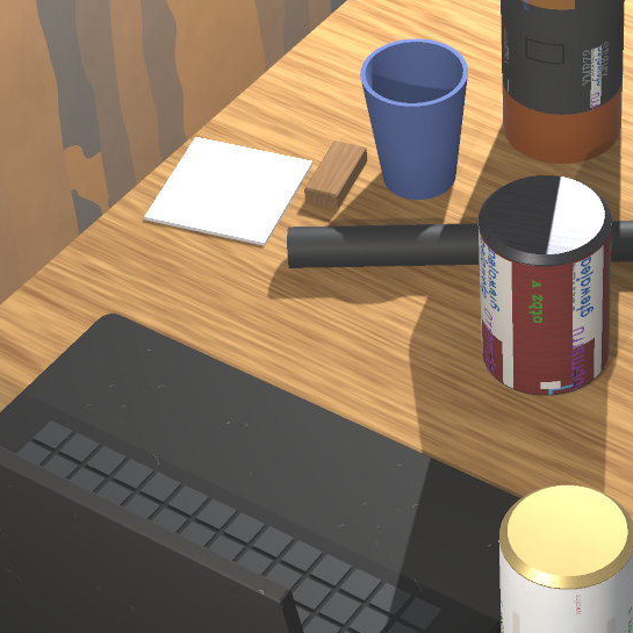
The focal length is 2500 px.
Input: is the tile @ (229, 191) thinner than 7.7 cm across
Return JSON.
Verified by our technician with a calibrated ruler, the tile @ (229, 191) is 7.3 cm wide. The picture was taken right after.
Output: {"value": true}
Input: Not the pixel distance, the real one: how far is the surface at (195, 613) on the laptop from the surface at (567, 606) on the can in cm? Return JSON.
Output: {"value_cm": 16.5}
